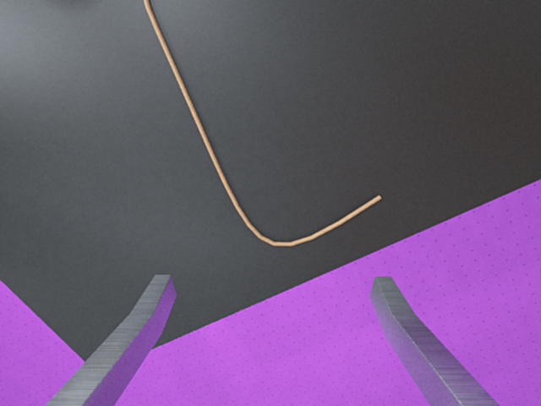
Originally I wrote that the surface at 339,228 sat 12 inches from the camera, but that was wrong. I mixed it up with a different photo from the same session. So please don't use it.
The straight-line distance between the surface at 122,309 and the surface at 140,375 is 51 inches.
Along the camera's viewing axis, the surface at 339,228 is 11 inches out.
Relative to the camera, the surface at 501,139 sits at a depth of 9 inches.
